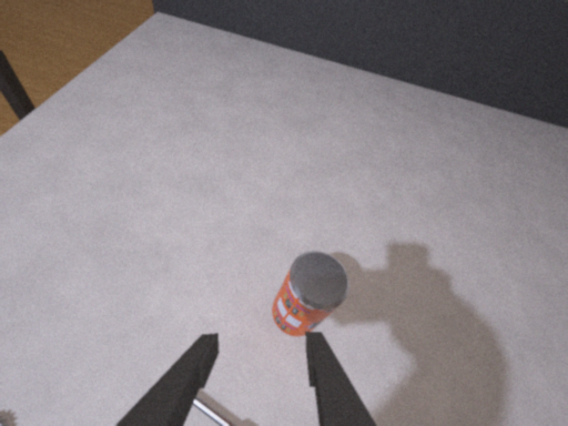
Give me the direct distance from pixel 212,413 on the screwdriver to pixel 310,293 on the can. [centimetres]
~16.7 centimeters
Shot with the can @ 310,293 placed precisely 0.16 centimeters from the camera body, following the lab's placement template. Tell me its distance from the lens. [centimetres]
0.16 centimeters can't be right. It looks like about 28.1 centimeters.
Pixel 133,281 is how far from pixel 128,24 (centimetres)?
~251.5 centimeters
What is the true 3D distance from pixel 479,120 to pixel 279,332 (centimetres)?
~86.8 centimeters
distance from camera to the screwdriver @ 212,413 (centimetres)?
~29.6 centimeters
